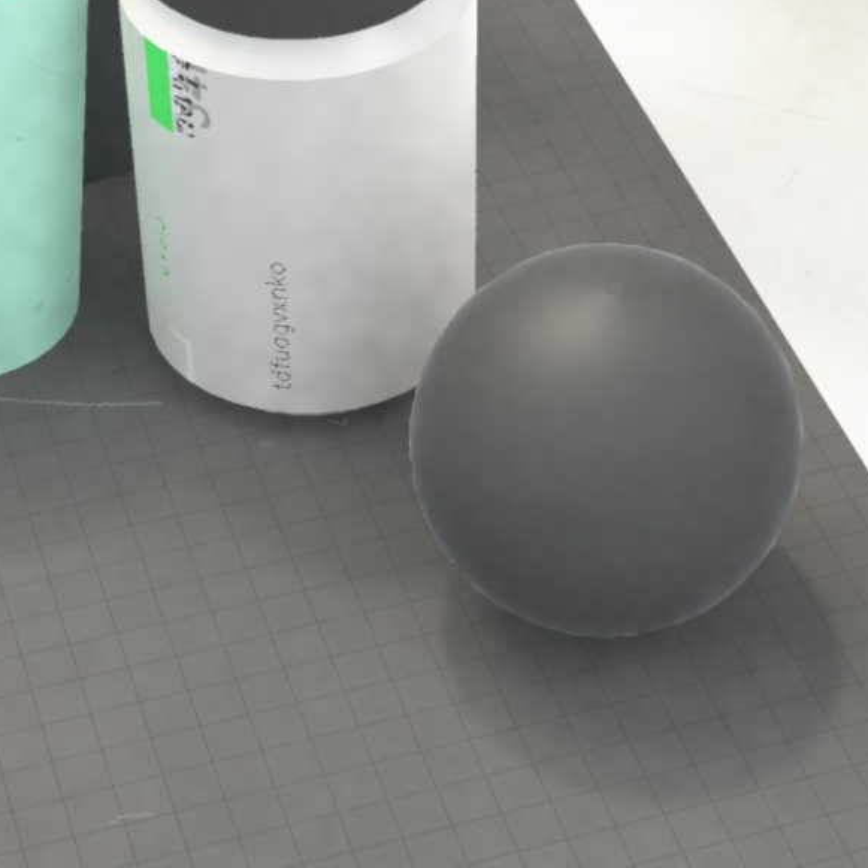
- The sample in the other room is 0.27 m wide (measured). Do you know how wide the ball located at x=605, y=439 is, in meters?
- 0.065 m.
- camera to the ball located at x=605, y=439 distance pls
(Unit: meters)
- 0.462 m.
